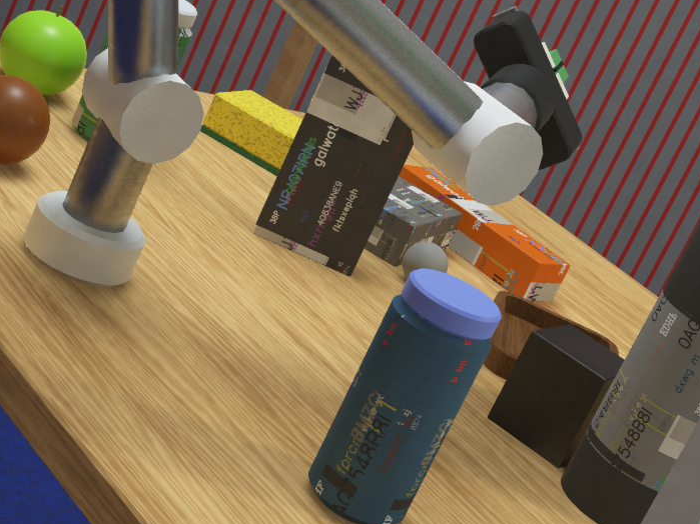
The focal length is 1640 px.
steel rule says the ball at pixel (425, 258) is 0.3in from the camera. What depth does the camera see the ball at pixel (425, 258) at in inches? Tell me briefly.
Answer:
That 0.3in doesn't fit this picture. I'd estimate 53.6in.
